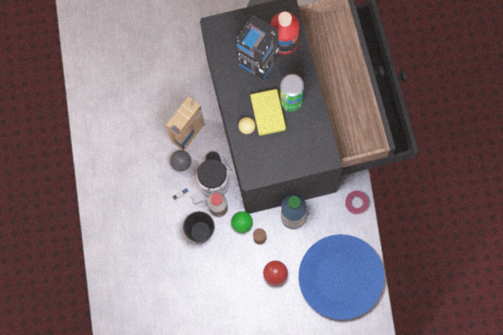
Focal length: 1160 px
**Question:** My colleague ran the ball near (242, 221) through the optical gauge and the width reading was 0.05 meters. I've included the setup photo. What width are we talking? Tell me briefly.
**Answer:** In reality, the ball near (242, 221) is 0.05 meters wide.

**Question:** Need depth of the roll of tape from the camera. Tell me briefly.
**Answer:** The range from the camera to the roll of tape is 2.79 meters.

